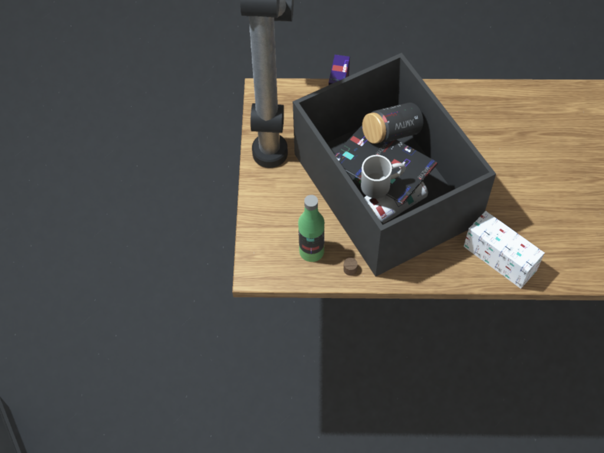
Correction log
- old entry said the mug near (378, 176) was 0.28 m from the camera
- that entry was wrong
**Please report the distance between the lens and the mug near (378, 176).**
The mug near (378, 176) sits 2.21 m from the camera.

